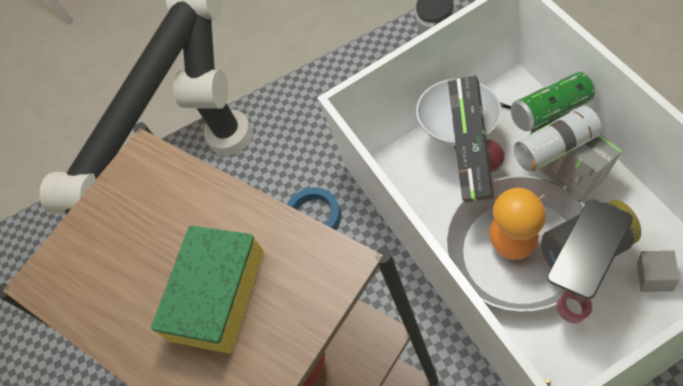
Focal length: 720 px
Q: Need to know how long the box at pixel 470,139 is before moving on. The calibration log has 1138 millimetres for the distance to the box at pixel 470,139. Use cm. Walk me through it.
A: Depth ≈ 113.8 cm (from the question)
Opposite edges: (462, 78), (478, 200)
Span in the image = sqrt((478 - 462)^2 + (200 - 78)^2) = 123 px
True span = depth * span in the image / focal length = 113.8 * 123 / 720 = 19.4 cm
